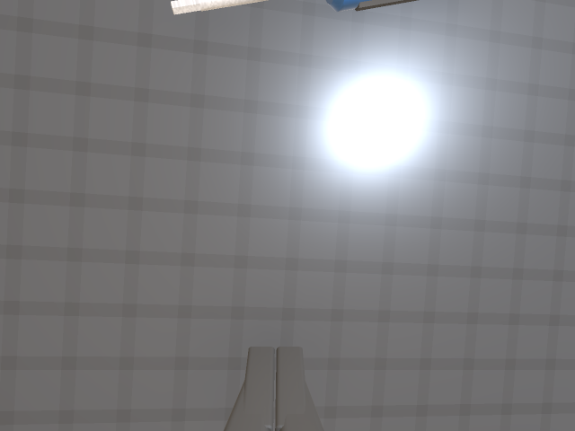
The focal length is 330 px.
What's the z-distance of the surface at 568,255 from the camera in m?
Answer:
0.159 m
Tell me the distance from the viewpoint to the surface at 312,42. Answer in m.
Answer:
0.14 m
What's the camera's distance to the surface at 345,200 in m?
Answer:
0.144 m
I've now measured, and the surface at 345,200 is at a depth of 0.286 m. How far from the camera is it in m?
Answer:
0.286 m
